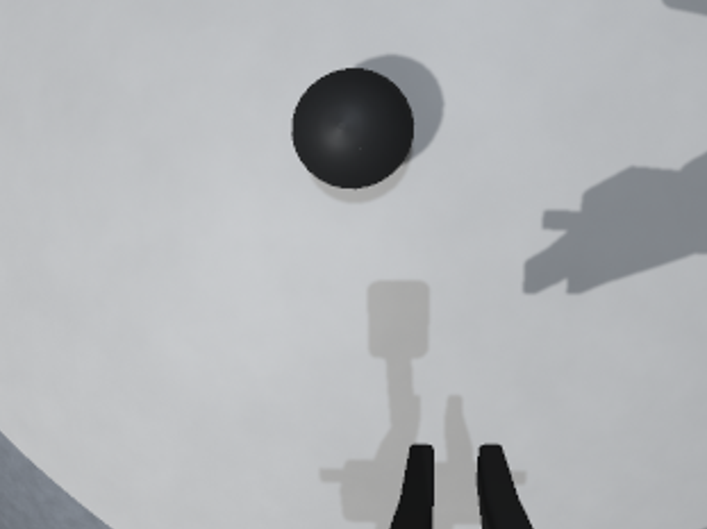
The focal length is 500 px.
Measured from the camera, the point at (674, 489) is 32.4 centimetres away.
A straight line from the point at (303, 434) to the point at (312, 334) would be 8.1 centimetres long.
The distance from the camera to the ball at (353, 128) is 23.8 centimetres.
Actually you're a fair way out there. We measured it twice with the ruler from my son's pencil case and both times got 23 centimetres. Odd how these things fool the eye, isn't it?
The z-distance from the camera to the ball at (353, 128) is 23 centimetres.
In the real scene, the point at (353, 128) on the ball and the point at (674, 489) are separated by 35.9 centimetres, point to point.
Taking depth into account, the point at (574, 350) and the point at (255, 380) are 21.7 centimetres apart.
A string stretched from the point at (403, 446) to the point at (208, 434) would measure 14.9 centimetres.
